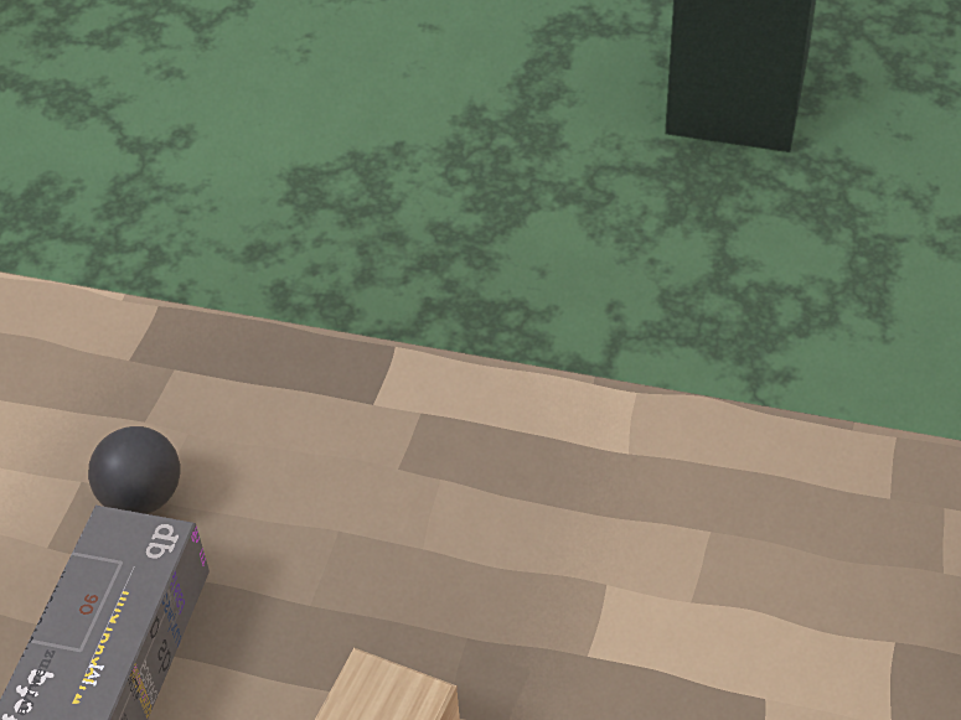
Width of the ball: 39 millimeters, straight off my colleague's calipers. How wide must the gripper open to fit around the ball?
39 millimeters
